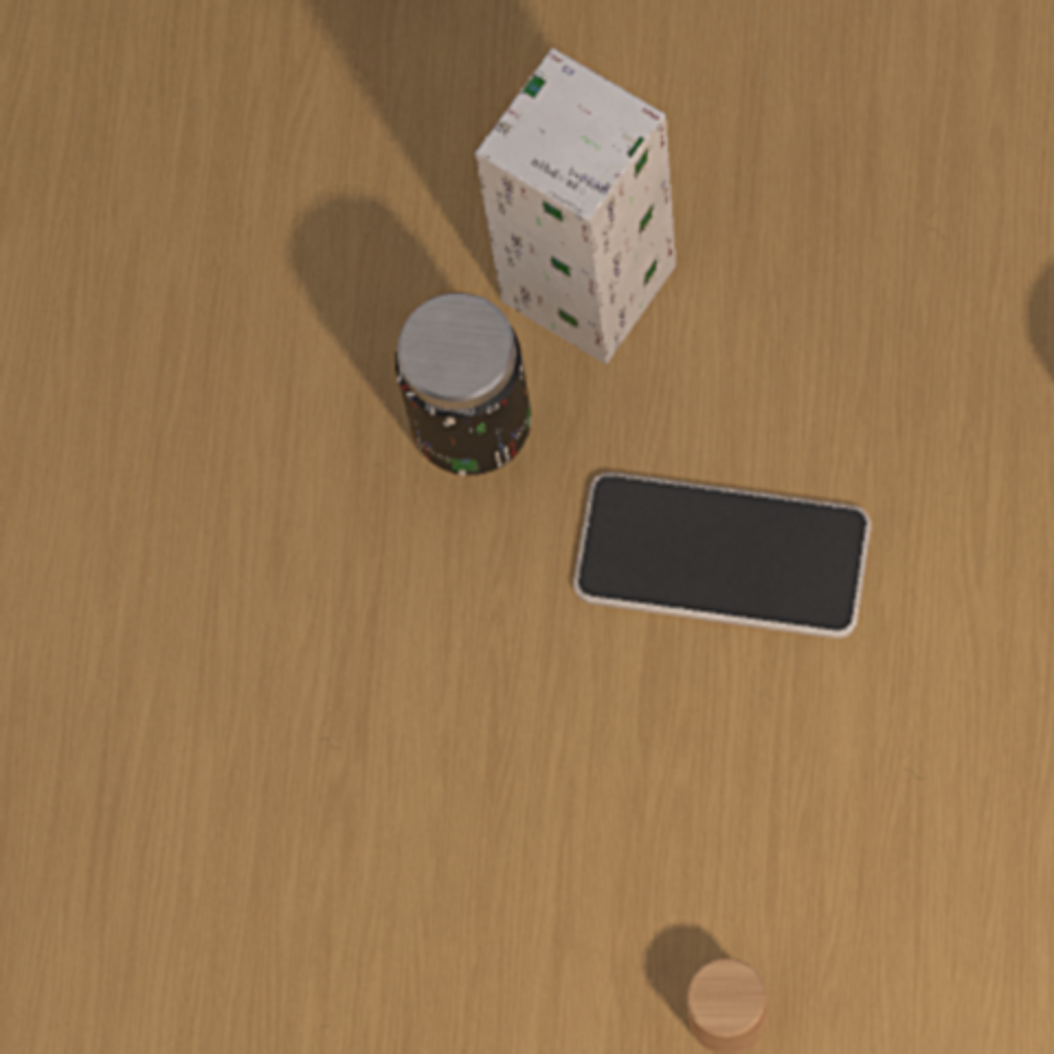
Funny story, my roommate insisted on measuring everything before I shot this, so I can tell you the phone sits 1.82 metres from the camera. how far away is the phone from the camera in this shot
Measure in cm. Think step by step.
Depth = 182.0 cm (from the question)
No estimate is needed, so the answer is 182.0 cm.
